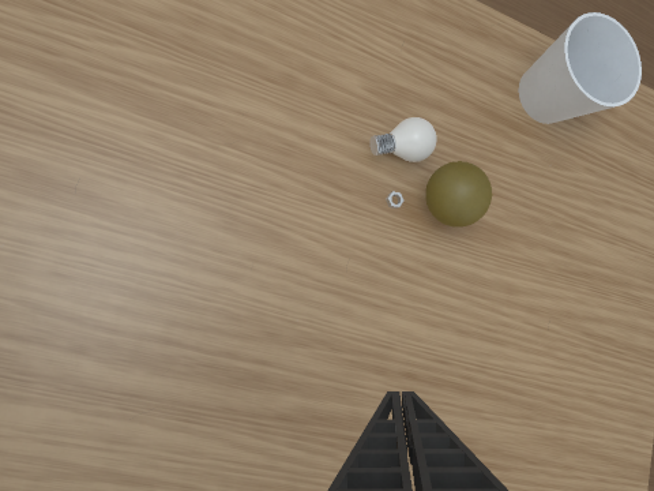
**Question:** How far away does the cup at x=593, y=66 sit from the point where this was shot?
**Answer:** 18.2 in

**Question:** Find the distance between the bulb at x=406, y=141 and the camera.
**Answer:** 16.1 in

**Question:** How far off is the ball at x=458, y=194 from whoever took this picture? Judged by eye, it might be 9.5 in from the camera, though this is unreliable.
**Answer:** 15.5 in

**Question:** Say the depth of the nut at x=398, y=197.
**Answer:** 17 in

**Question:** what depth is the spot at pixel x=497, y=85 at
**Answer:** 18.8 in

